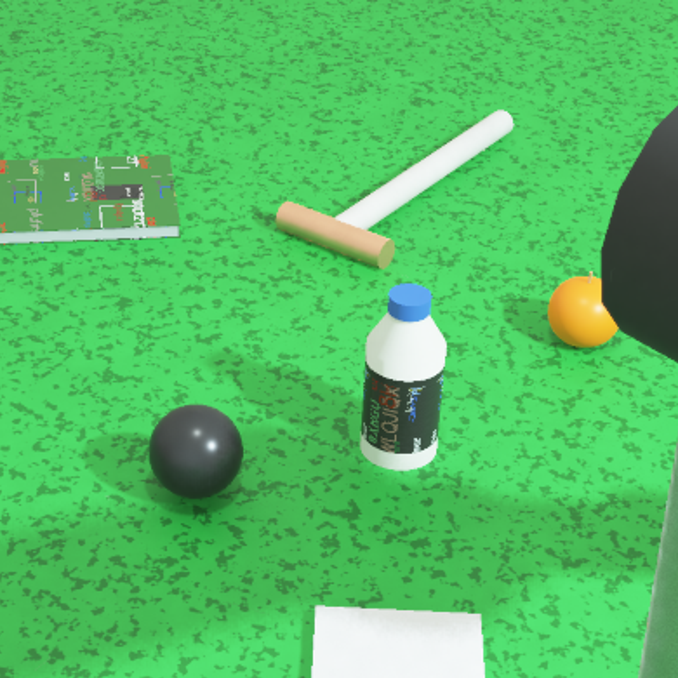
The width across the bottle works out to 5 centimeters.
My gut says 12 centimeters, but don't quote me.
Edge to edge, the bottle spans 5 centimeters.
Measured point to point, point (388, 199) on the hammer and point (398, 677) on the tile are 60 centimeters apart.
